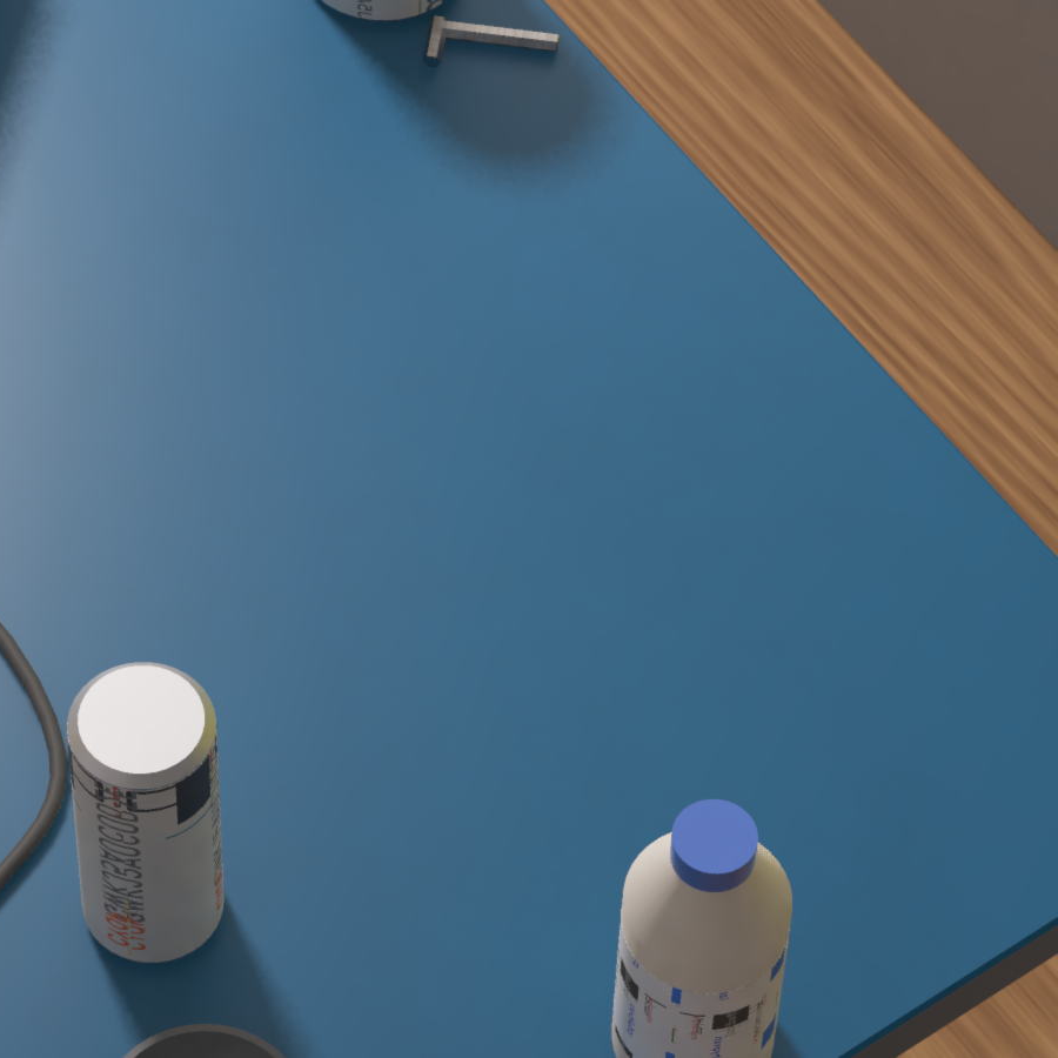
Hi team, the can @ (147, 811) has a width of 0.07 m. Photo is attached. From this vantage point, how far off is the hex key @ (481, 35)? 2.93 m
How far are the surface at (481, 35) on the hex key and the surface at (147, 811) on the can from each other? 0.63 m
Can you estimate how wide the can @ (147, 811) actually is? 0.07 m
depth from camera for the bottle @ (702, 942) 2.45 m
